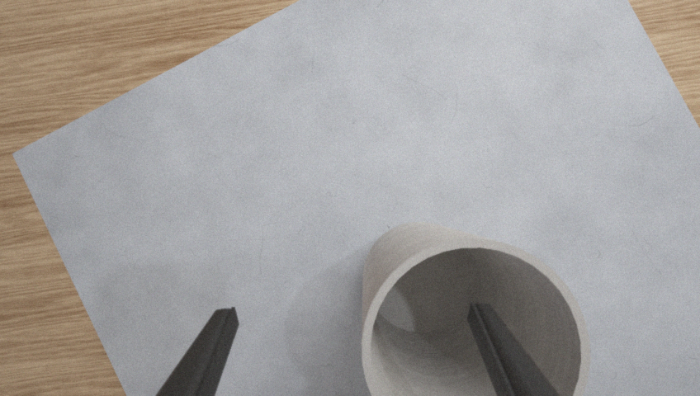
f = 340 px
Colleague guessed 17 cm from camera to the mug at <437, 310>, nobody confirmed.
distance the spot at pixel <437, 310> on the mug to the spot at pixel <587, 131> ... 15.5 cm
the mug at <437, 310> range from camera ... 22.2 cm
